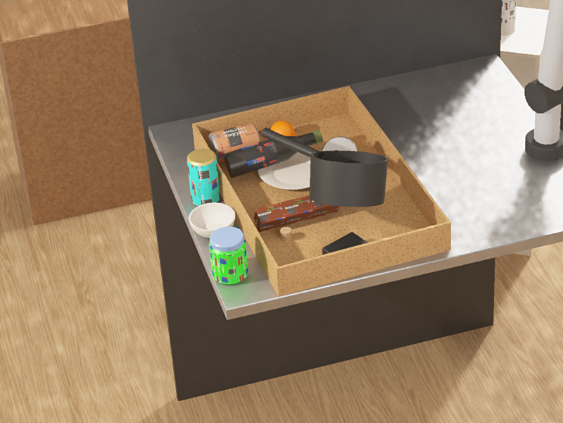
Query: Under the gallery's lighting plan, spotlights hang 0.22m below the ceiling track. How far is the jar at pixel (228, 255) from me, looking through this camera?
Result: roughly 3.56m
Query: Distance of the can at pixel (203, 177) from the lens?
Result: roughly 3.79m
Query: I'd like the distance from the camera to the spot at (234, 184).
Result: roughly 3.9m
